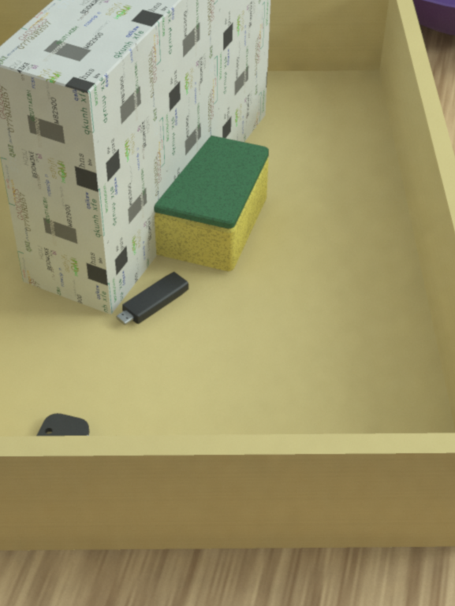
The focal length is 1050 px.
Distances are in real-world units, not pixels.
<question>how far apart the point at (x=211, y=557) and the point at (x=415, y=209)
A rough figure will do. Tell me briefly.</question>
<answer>Looks like 26 cm.</answer>
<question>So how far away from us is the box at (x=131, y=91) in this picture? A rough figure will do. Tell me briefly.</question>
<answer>Roughly 52 cm.</answer>
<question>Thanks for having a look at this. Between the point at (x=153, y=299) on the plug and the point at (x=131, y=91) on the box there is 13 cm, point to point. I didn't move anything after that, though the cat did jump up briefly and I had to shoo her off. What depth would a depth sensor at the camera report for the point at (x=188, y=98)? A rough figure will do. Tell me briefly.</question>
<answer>62 cm from the camera.</answer>
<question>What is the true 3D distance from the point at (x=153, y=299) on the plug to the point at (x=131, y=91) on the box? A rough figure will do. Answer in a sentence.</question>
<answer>It's 13 cm, as stated.</answer>
